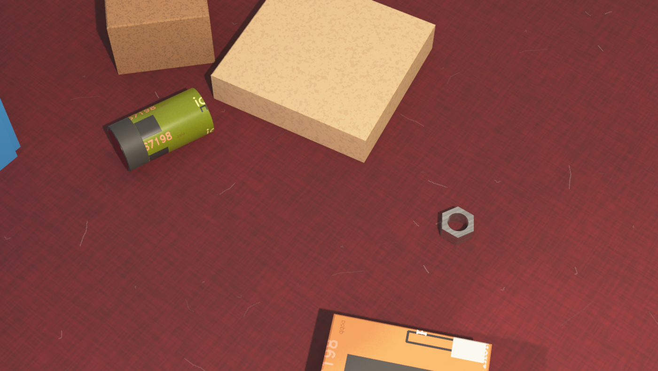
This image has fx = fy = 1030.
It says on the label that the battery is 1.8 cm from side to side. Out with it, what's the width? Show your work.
Real span = 1.8 cm (your figure)
No estimate is needed, so the answer is 1.8 cm.
